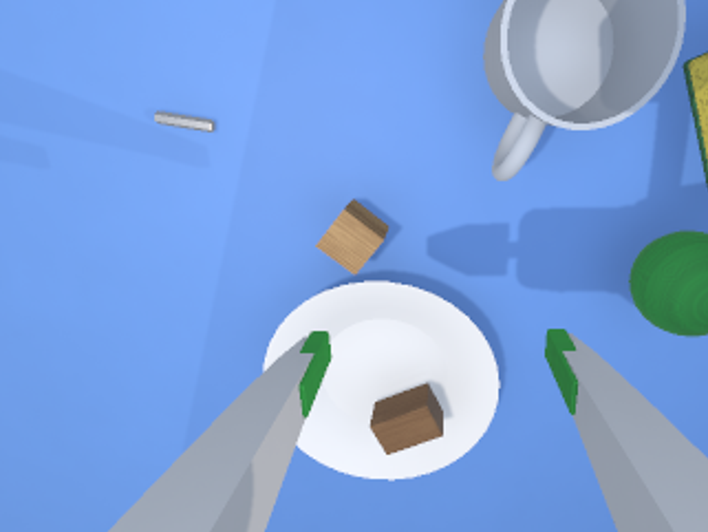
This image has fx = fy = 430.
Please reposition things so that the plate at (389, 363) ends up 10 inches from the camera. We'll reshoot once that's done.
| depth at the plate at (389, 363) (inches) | 13 |
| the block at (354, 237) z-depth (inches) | 11 |
